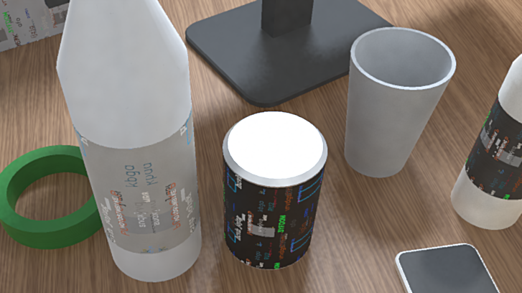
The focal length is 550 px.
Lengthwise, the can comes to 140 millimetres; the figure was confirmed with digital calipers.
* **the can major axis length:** 140 millimetres
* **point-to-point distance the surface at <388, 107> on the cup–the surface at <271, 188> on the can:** 156 millimetres
